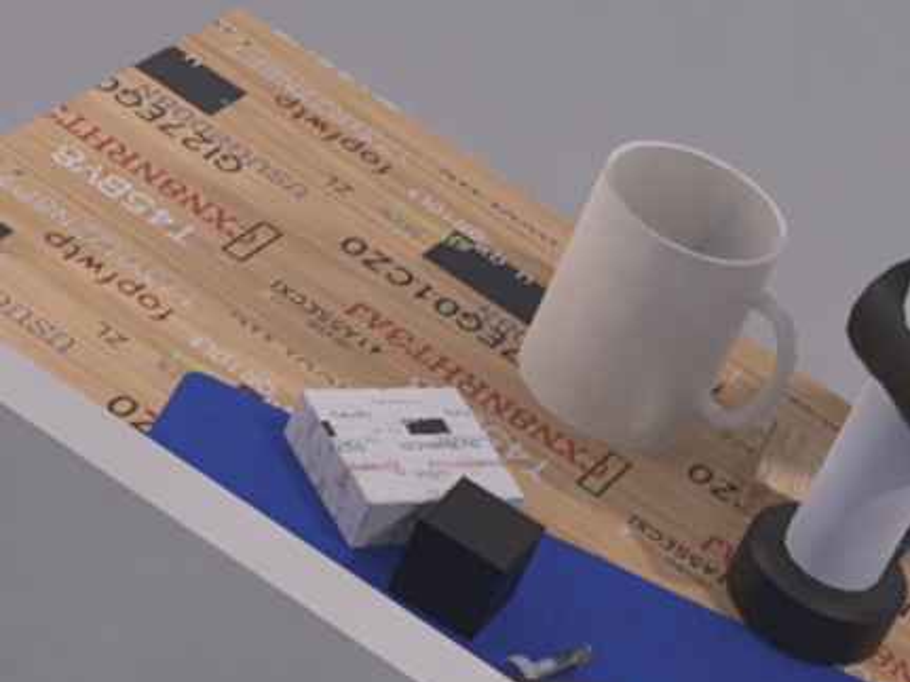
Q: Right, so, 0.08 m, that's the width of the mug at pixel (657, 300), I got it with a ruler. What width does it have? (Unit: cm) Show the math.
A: Physical size = 8.0 cm (given)
So the width is 8.0 cm.
